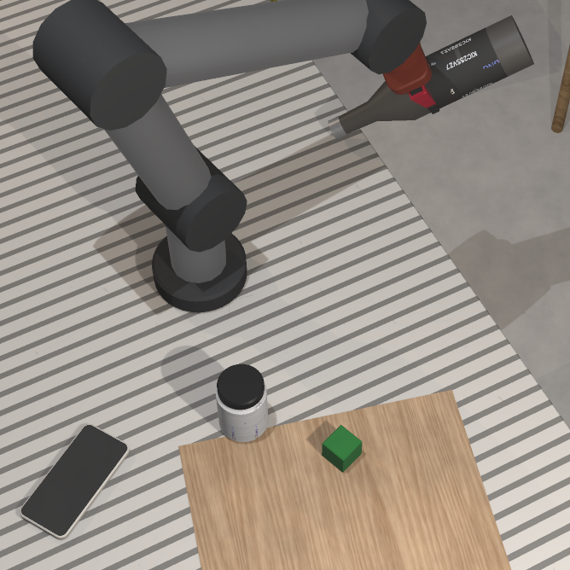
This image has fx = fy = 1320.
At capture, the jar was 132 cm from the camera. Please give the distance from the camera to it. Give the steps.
Depth = 132.0 cm (given)
So the depth is 132.0 cm.
